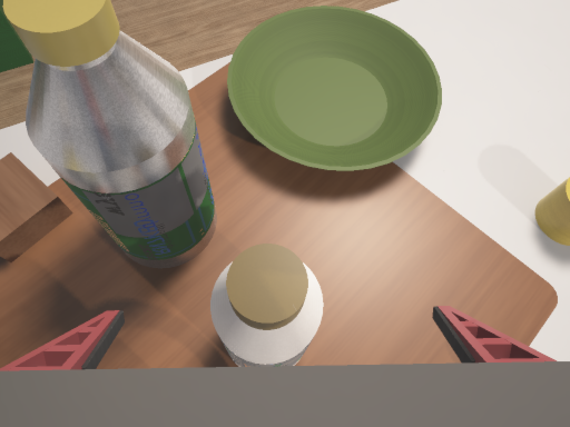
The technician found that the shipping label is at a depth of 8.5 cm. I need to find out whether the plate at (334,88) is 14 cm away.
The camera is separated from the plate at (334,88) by 32.1 cm.
